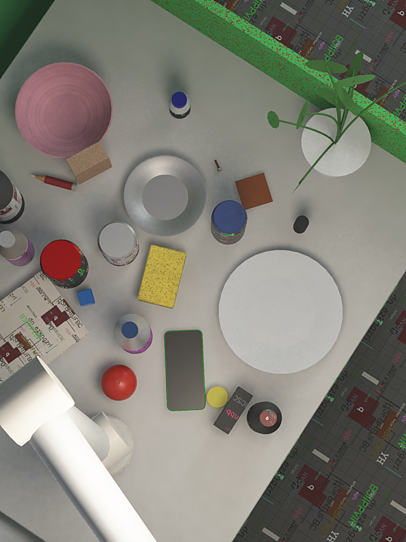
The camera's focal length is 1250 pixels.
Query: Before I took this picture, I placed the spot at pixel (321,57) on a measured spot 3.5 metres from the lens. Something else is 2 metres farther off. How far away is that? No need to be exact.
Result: It works out to 5.5 metres.
